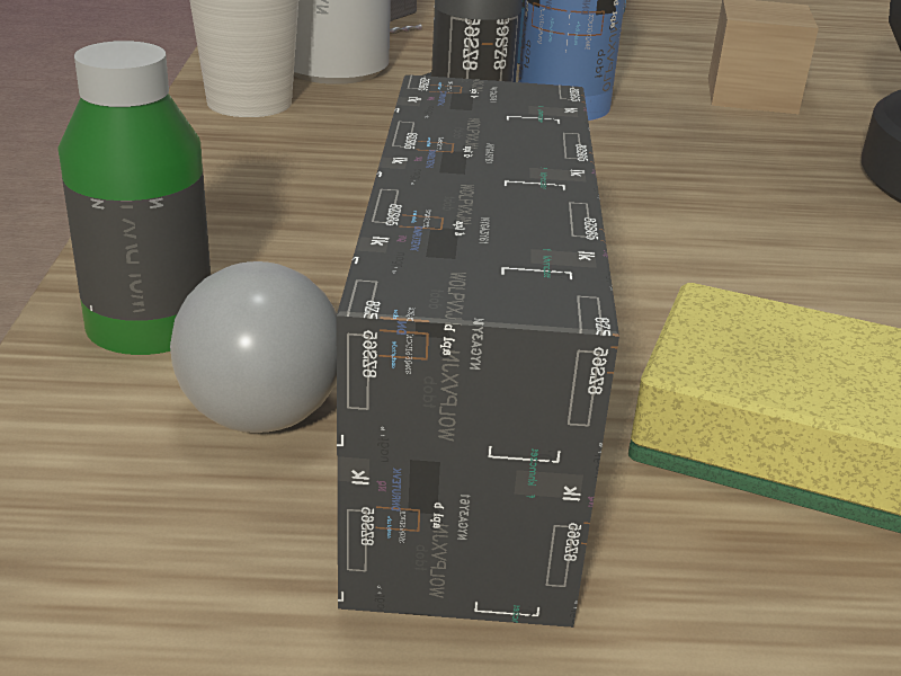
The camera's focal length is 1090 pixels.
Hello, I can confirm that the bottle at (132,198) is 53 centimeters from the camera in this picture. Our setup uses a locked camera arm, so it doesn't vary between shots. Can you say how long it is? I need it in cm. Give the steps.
Depth ≈ 53.0 cm (as stated)
Opposite edges: (120, 40), (147, 354)
Apparent span = √((147 - 120)² + (354 - 40)²) = 315 px
Actual span = depth · apparent span / focal length = 53.0 · 315 / 1090 = 15.3 cm
